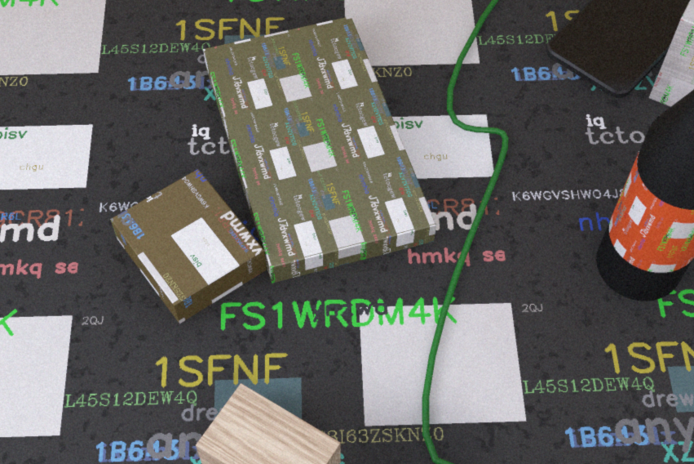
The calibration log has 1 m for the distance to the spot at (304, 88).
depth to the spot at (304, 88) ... 1 m
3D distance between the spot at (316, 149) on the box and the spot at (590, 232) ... 0.262 m
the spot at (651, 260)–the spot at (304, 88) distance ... 0.362 m
